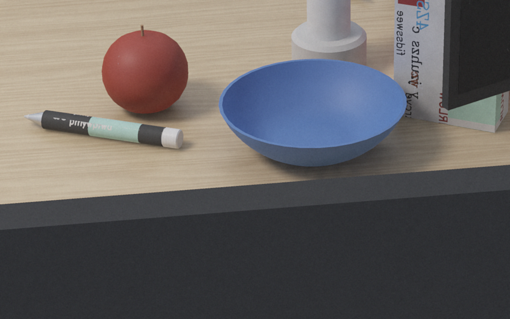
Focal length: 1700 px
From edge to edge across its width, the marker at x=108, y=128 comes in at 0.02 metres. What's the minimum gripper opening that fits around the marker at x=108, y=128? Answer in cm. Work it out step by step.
Actual size ≈ 2.0 cm (as stated)
There's nothing to calculate: the width is 2.0 cm.
